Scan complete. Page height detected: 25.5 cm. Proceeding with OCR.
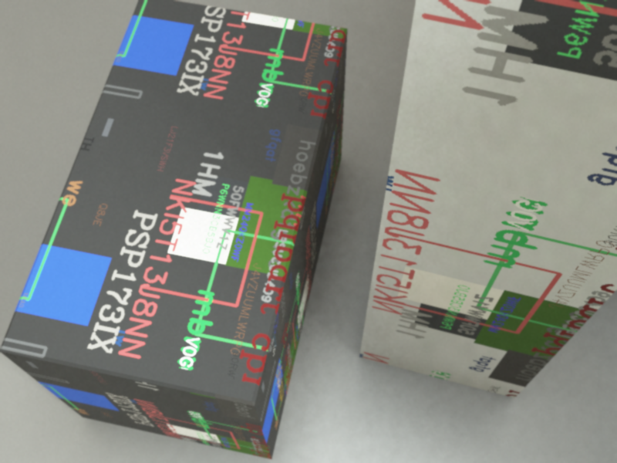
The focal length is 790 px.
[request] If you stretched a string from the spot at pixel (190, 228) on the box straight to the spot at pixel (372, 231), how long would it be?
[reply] about 10 cm
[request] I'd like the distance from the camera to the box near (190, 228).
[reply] about 20.7 cm
